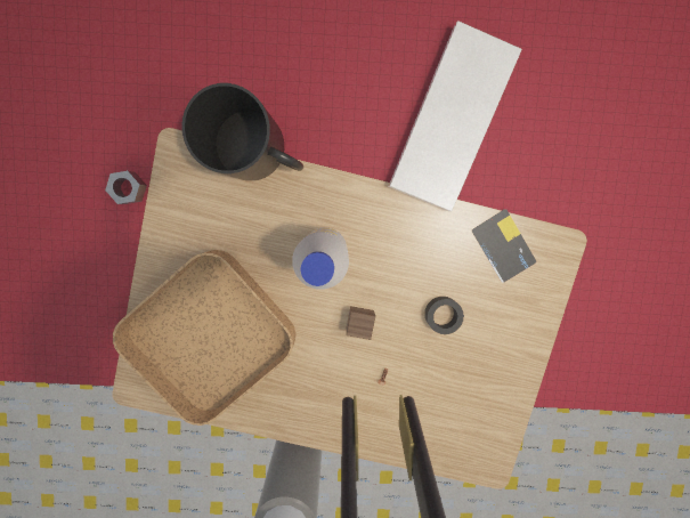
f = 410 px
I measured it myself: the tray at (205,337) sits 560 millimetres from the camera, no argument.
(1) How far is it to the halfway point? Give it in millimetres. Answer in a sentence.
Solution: That would be 280 millimetres.
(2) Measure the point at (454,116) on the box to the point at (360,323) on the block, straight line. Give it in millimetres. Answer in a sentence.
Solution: I get 285 millimetres.
